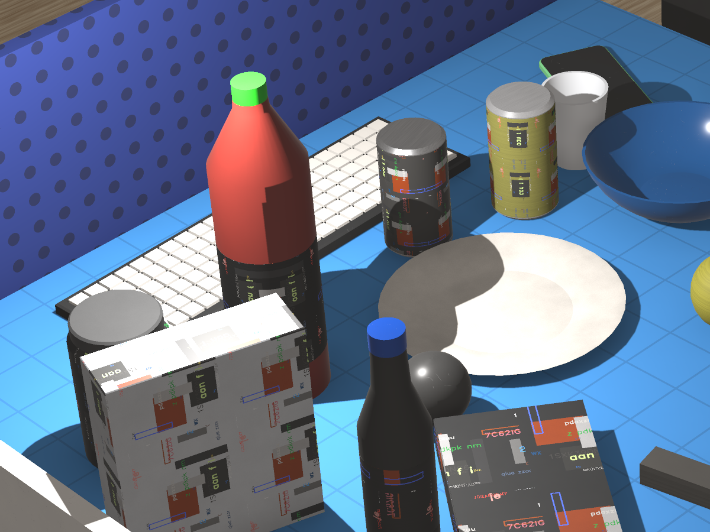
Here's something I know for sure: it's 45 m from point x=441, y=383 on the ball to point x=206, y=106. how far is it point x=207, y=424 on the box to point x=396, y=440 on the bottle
0.16 m

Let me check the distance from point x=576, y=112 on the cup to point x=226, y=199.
0.49 m

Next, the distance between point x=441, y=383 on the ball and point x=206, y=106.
It looks closer to 0.49 m, so I'd double-check that 45 m.

